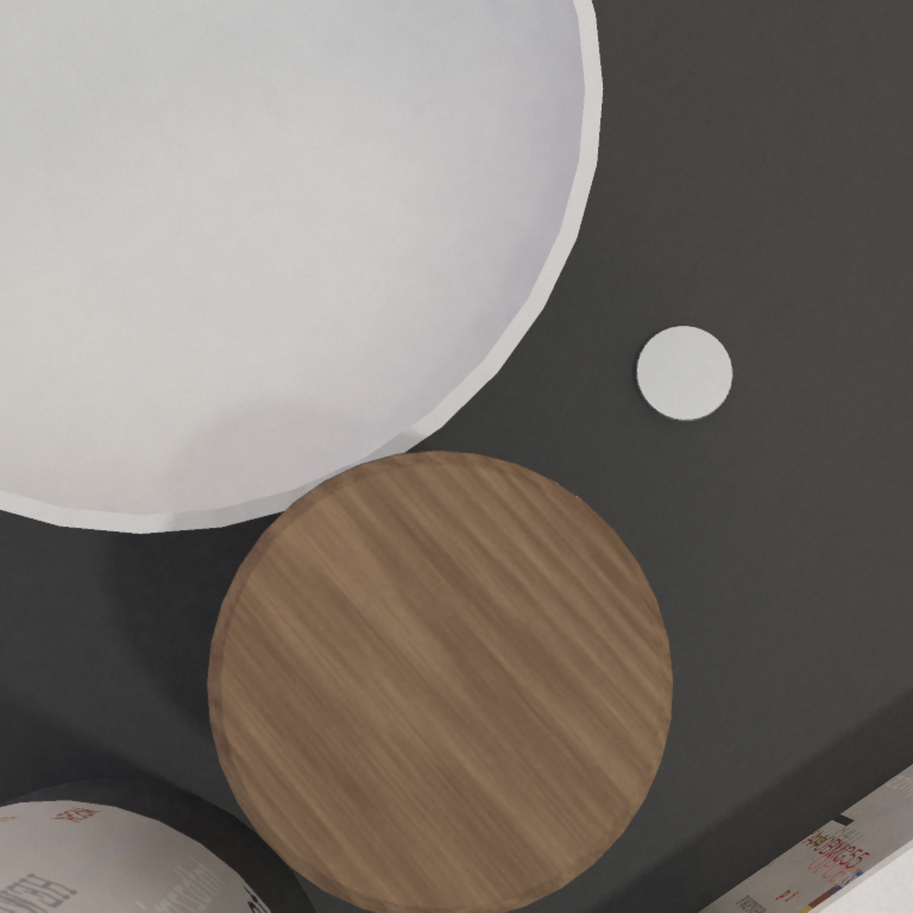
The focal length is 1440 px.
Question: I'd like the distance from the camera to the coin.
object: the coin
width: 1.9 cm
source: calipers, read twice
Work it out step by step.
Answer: Real size = 1.9 cm (given)
Opposite edges: (640, 352), (727, 395)
Size in the image = sqrt((727 - 640)**2 + (395 - 352)**2) = 97 px
Distance = focal length * real size / size in the image = 1440 * 1.9 / 97 = 28.2 cm
